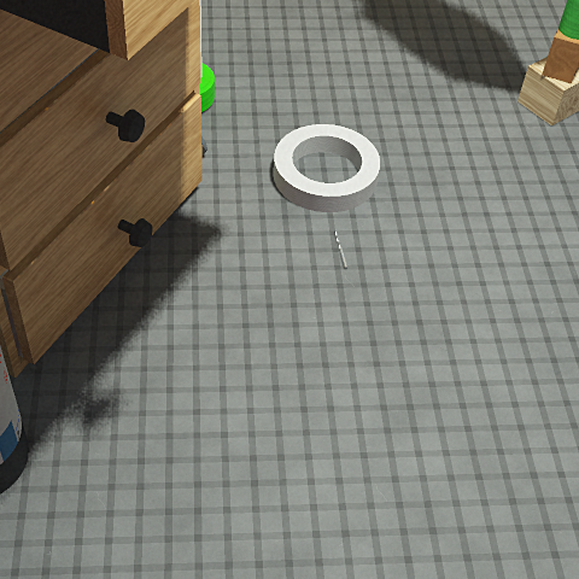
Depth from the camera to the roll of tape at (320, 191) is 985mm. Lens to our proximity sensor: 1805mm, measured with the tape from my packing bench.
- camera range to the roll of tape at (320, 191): 985mm.
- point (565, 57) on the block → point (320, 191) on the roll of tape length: 318mm.
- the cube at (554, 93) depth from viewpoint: 1072mm.
